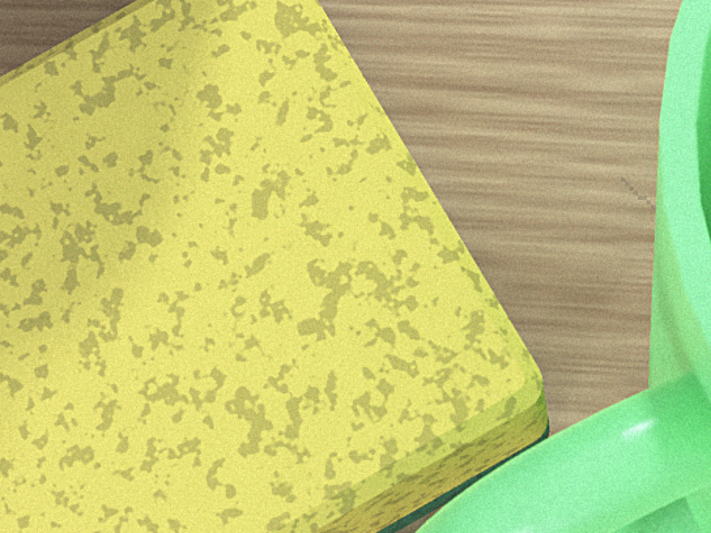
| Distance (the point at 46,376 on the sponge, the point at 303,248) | 3 cm. |
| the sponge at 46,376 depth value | 30 cm. |
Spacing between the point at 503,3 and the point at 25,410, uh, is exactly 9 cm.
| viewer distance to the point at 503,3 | 35 cm. |
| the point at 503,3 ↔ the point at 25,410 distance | 9 cm. |
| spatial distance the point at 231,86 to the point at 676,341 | 9 cm. |
